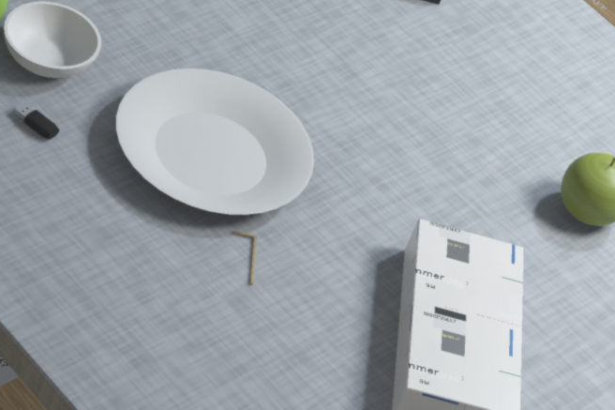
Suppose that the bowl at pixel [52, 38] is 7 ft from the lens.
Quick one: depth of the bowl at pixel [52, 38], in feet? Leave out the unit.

7

